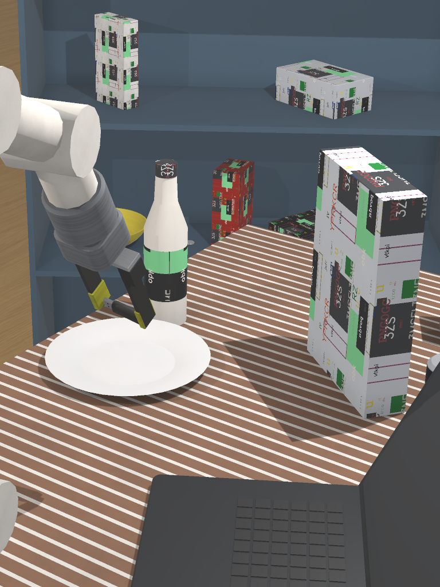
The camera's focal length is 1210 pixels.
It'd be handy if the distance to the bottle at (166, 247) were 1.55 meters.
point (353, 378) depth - 1.48 meters
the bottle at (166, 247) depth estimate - 1.62 meters
